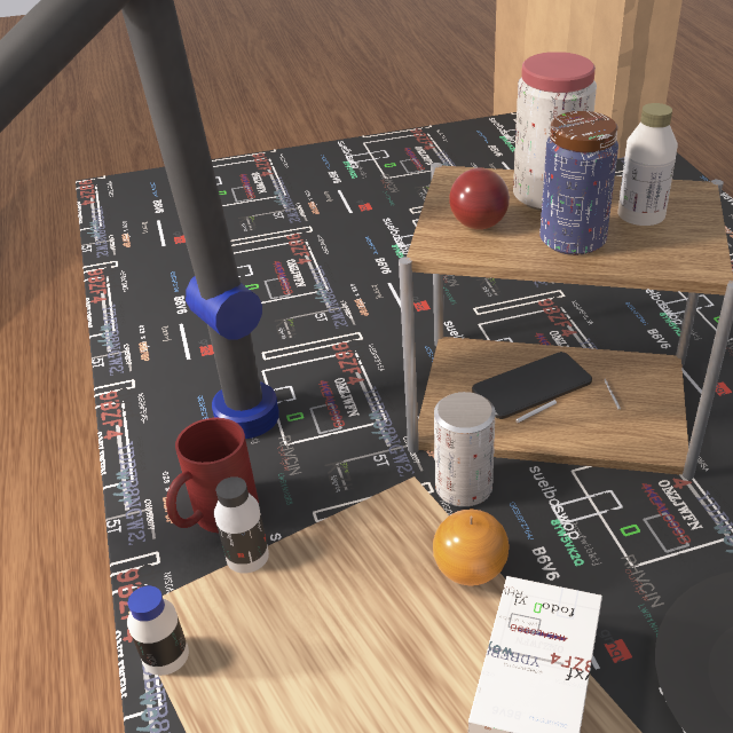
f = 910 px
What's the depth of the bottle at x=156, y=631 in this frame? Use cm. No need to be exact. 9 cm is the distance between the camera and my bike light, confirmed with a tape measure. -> approximately 84 cm
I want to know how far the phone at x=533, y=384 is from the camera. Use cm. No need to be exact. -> approximately 114 cm
